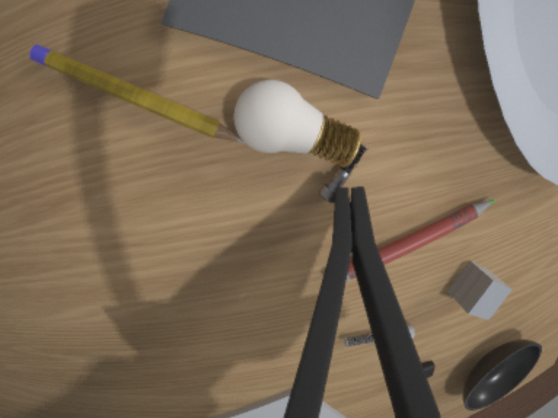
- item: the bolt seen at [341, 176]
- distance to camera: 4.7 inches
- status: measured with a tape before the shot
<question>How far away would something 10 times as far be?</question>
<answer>47 inches</answer>
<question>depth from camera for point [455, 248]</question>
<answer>~5.8 inches</answer>
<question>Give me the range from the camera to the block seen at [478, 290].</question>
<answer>~5.4 inches</answer>
